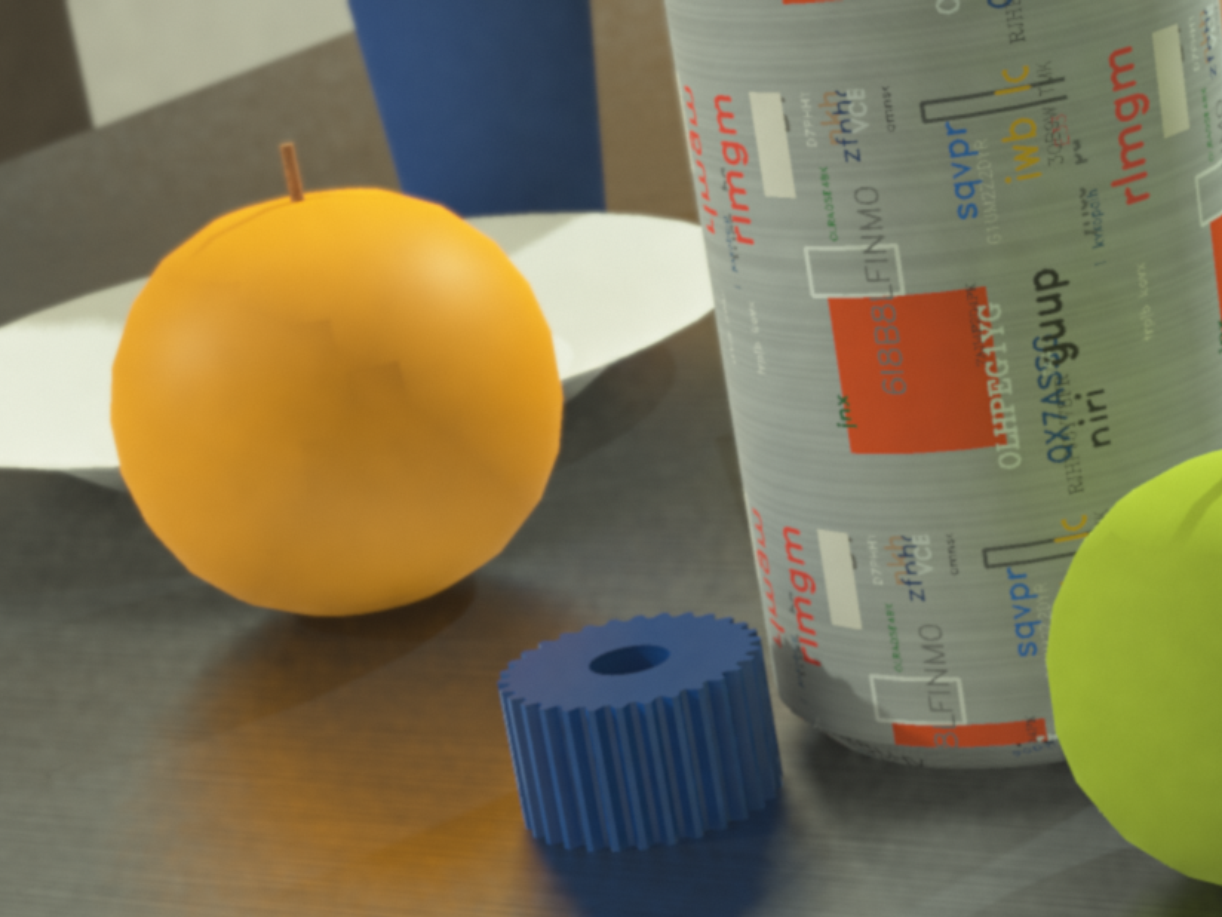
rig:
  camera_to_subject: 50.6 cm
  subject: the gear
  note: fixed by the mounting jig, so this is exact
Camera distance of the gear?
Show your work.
Depth = 50.6 cm (given)
No estimate is needed, so the answer is 50.6 cm.
